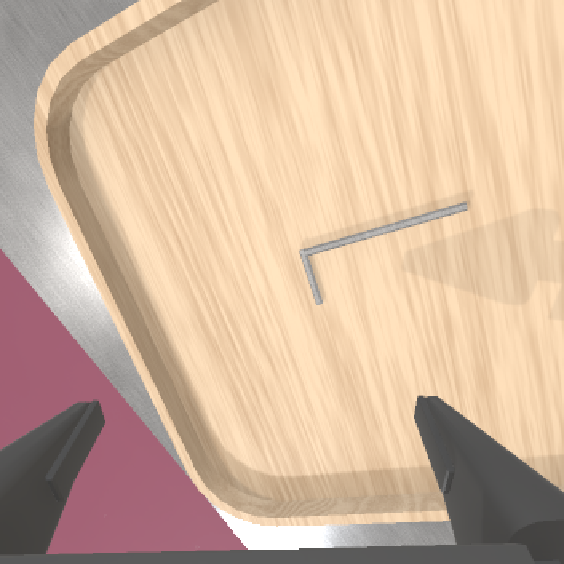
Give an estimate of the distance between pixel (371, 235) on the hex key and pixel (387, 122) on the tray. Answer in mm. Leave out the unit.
45
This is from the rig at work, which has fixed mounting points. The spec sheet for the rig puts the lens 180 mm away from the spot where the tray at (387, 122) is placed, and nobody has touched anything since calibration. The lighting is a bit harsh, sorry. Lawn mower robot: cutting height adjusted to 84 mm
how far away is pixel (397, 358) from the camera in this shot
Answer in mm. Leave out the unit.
204
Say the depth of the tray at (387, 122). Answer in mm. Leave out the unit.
180
